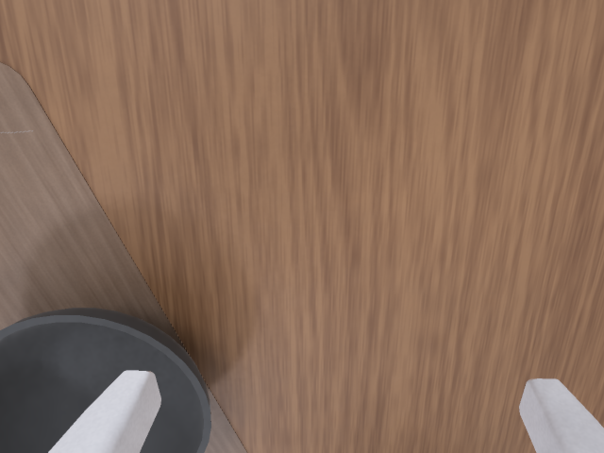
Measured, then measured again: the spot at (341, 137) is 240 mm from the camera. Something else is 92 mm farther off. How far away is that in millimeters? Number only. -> 332
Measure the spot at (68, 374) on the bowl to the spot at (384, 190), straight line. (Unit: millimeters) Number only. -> 229
